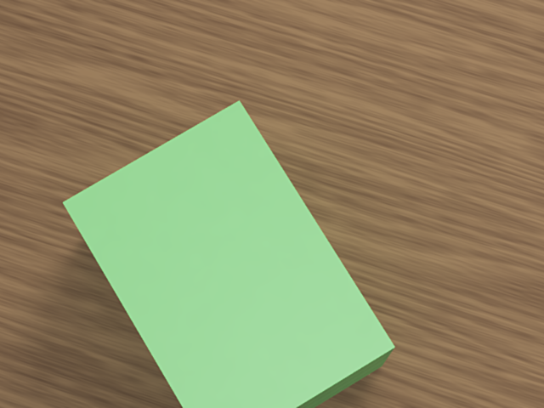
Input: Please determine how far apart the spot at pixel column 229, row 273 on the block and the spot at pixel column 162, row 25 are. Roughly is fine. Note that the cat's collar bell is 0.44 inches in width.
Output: 4 inches
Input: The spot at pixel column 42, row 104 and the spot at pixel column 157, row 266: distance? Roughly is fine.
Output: 3 inches
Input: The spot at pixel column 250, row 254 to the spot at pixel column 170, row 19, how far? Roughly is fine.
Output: 4 inches
